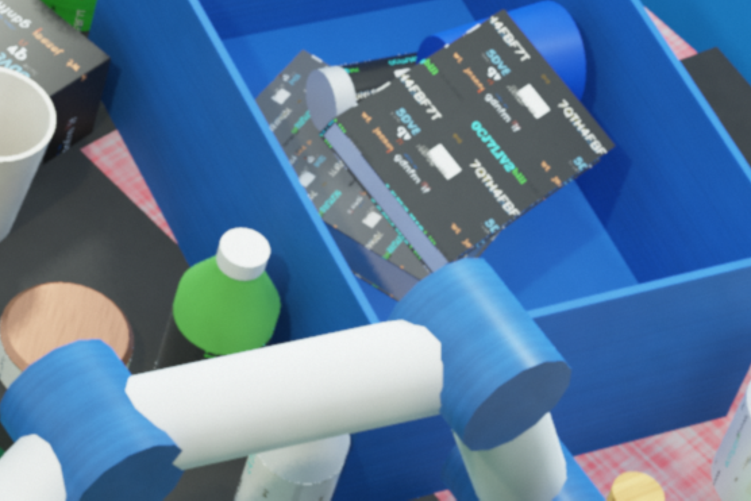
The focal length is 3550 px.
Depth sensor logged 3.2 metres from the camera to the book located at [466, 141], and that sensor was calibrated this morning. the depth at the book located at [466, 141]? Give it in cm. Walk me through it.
Distance from the camera: about 320.0 cm (given)
Answer: 320.0 cm
